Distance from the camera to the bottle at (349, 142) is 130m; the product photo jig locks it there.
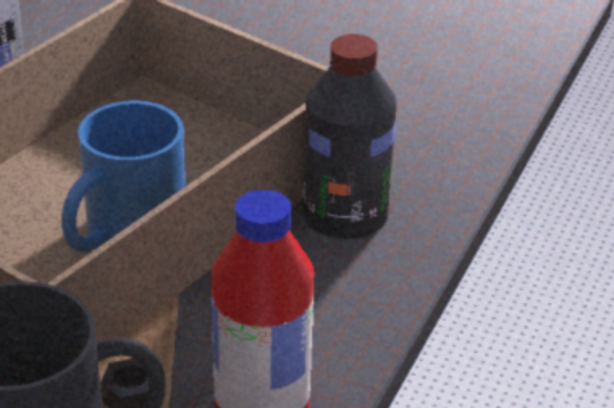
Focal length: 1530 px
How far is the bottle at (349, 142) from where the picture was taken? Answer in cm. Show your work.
130m can't be right, so I'll go by the picture.
True span ≈ 13.9 cm
Edge pixels: (345, 238), (354, 35)
Span in pixels = √((354 − 345)² + (238 − 35)²) = 203 px
Depth = focal length × true span / span in pixels = 1530 × 13.9 / 203 = 104.8 cm
